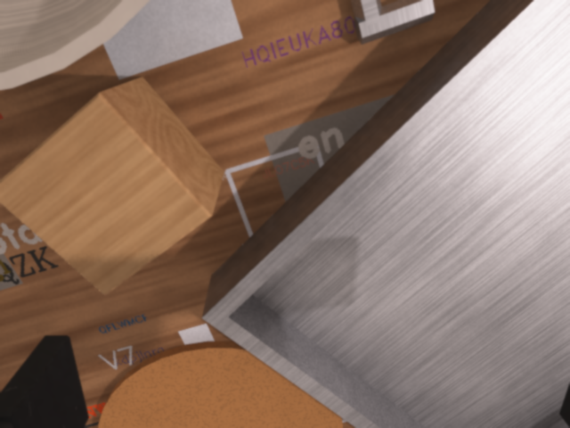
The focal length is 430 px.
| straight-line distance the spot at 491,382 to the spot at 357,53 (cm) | 13.6 |
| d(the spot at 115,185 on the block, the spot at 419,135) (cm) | 7.4 |
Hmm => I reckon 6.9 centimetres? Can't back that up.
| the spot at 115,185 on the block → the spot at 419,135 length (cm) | 7.4 |
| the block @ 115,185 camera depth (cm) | 9.6 |
